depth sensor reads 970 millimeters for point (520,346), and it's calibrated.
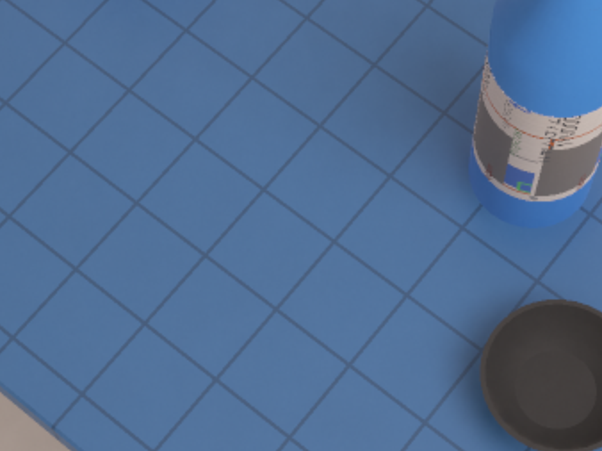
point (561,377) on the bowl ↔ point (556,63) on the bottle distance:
221 millimeters
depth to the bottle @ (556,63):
828 millimeters
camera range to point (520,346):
970 millimeters
